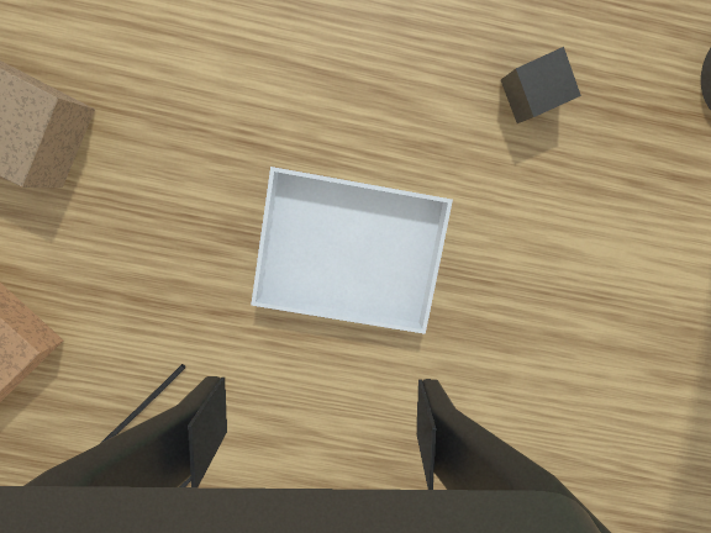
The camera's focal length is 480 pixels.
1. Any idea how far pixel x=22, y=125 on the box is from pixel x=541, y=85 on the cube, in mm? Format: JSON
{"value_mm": 407}
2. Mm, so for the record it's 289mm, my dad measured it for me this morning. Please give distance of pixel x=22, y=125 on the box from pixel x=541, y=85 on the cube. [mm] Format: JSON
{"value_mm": 289}
